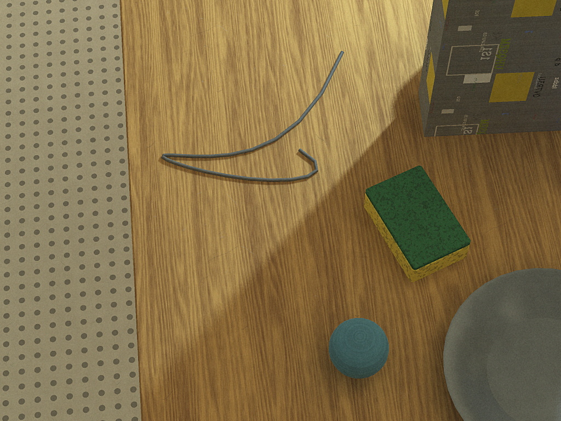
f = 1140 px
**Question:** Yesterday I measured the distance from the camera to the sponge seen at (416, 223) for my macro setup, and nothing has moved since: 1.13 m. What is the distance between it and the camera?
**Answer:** 1.13 m

